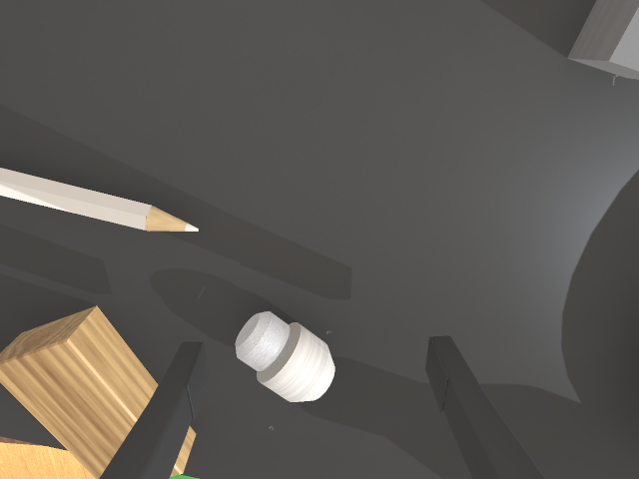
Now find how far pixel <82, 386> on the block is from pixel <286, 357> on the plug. 74mm
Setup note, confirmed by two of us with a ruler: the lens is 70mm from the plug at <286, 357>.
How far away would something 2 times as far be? 140mm
